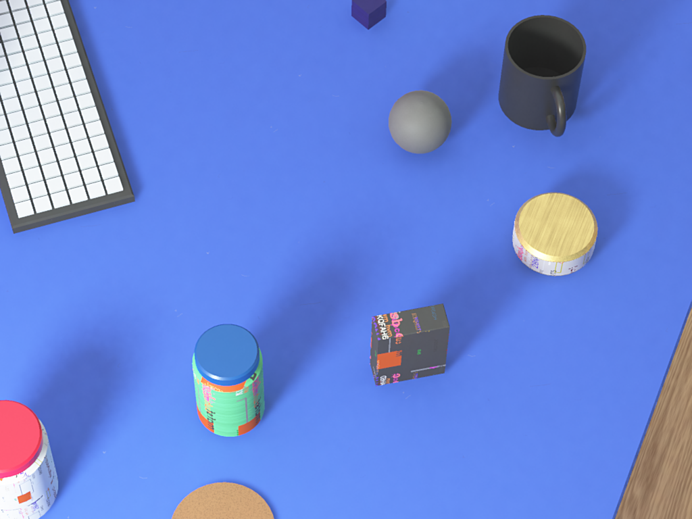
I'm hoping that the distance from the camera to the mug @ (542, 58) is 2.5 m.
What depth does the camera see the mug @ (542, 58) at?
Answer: Roughly 2.21 m
